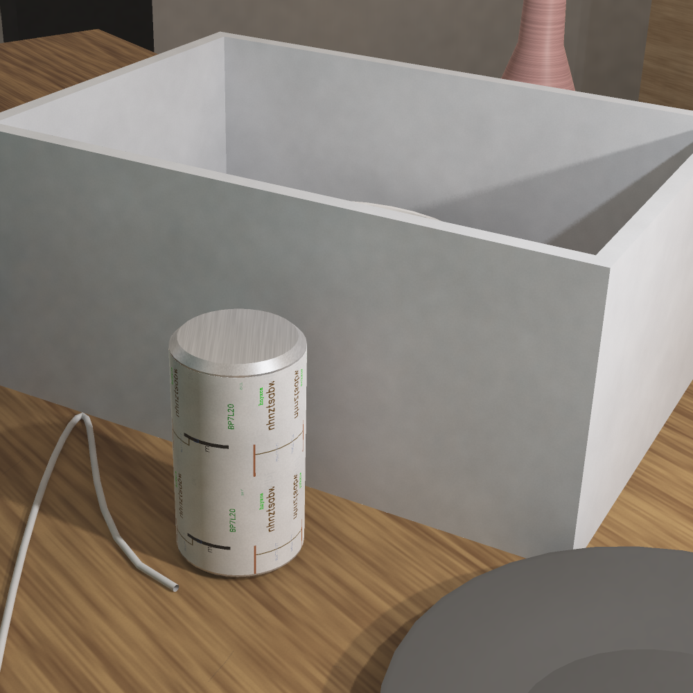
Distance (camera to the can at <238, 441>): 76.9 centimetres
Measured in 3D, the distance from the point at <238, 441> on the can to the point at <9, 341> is 31.7 centimetres.
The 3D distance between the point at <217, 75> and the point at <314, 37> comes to 364 centimetres.
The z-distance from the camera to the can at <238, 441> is 76.9 centimetres.
